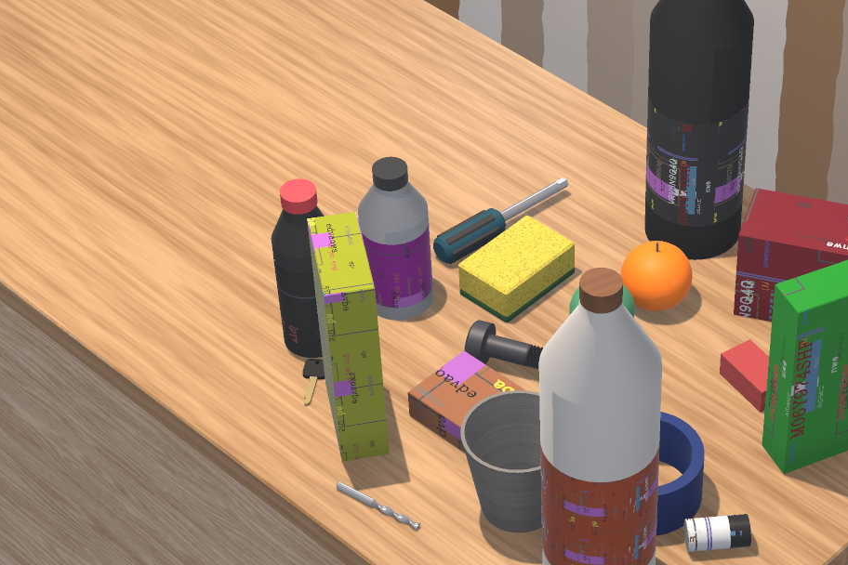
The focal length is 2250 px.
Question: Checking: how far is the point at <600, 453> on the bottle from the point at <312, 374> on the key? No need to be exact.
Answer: roughly 40 cm

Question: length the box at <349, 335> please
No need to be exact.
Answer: roughly 21 cm

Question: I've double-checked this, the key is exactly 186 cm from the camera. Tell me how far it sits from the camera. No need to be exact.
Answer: 186 cm

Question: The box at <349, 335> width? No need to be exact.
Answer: roughly 4 cm

